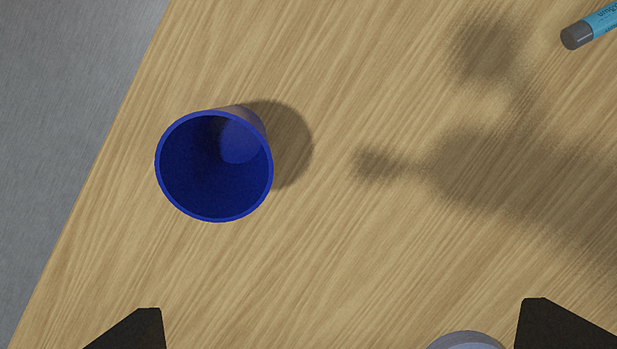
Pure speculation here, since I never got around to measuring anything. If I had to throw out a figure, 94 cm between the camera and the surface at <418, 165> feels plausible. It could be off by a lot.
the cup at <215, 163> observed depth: 32.1 cm
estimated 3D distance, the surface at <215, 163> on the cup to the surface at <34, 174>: 118.4 cm
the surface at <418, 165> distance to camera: 34.3 cm
